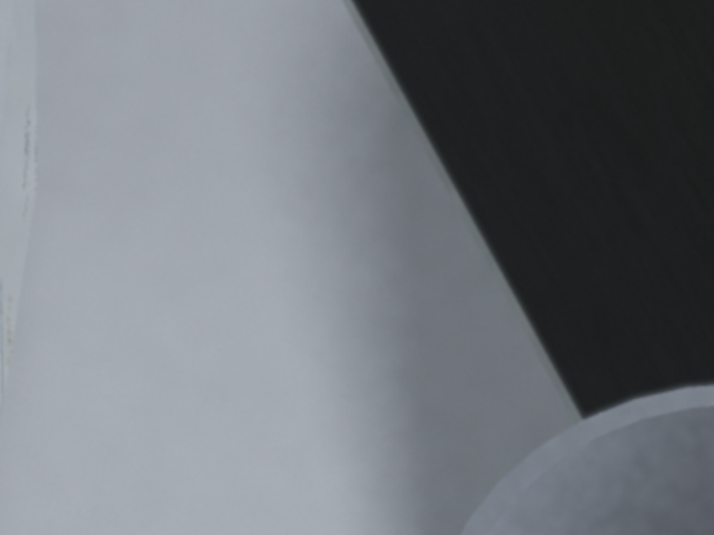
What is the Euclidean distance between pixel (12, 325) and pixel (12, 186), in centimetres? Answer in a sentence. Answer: The vector from pixel (12, 325) to pixel (12, 186) has a length of 3.4 centimetres.
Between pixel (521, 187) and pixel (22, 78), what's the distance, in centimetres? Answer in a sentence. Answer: The 3D distance between pixel (521, 187) and pixel (22, 78) comes to 80.8 centimetres.
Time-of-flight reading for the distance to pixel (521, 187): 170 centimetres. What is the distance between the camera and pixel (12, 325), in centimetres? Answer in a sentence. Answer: Pixel (12, 325) sits 91.5 centimetres from the camera.
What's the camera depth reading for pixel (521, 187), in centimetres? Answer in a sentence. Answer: Pixel (521, 187) sits 170 centimetres from the camera.
